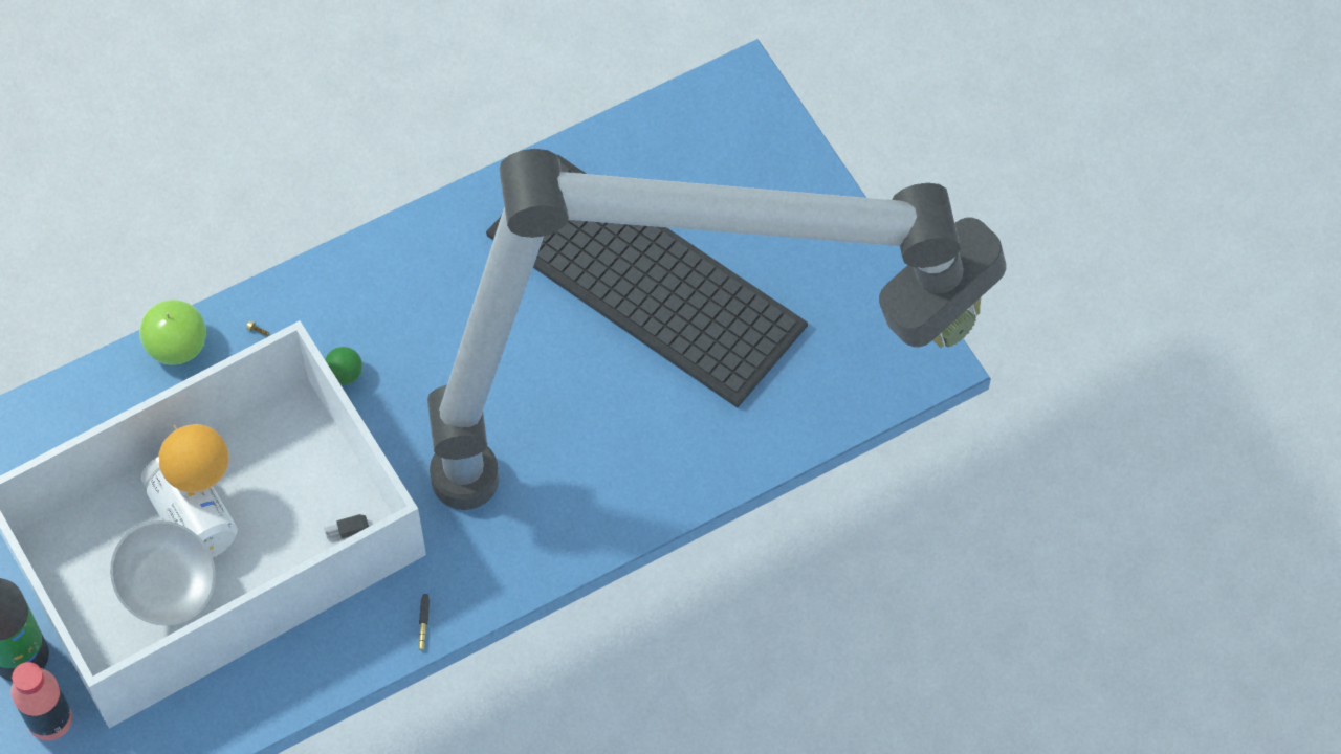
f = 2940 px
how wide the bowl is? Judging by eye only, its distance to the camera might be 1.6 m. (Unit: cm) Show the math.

Distance from the camera: about 308.1 cm
Opposite edges: (117, 595), (208, 549)
Size in the image = sqrt((208 - 117)^2 + (595 - 549)^2) = 102 px
Physical size = distance from the camera * size in the image / focal length = 308.1 * 102 / 2940 = 10.7 cm
